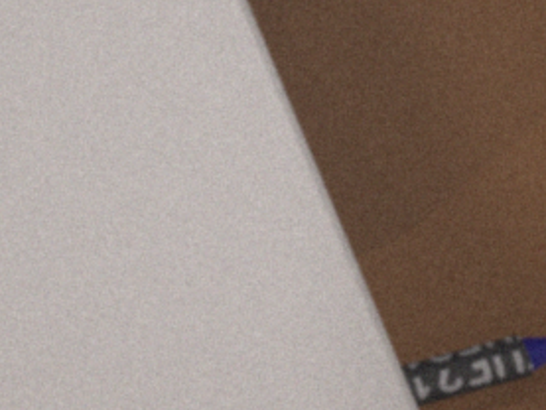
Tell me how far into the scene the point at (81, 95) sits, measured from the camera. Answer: 7.5 cm.
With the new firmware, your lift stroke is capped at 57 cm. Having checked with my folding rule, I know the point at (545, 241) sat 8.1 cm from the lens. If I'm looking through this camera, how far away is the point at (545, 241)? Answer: 8.1 cm.
